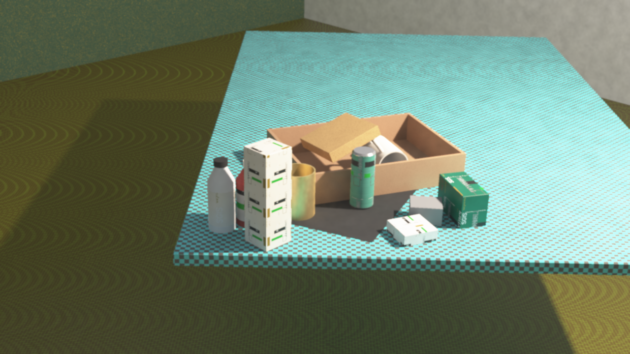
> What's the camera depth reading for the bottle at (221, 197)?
5.8 ft
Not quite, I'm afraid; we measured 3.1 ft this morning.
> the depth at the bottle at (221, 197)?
3.1 ft
